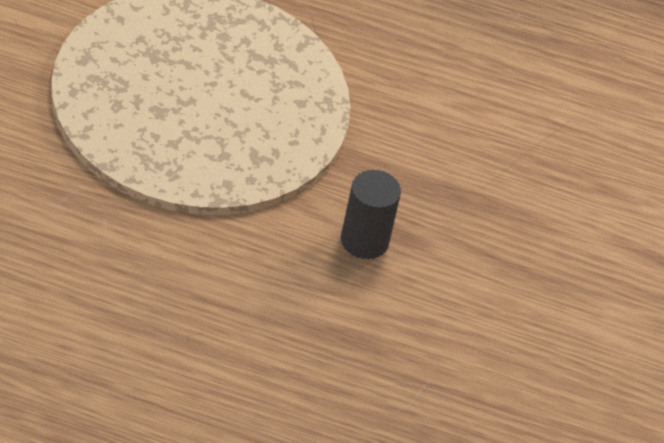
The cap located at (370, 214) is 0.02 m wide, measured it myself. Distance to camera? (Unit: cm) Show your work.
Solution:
Real size = 2.0 cm (your figure)
Edges: (346, 208), (394, 220)
Apparent size = √((394 − 346)² + (220 − 208)²) = 49 px
Focal length ≈ 3630 px
Depth = focal length × real size / apparent size = 3630 × 2.0 / 49 = 148.2 cm
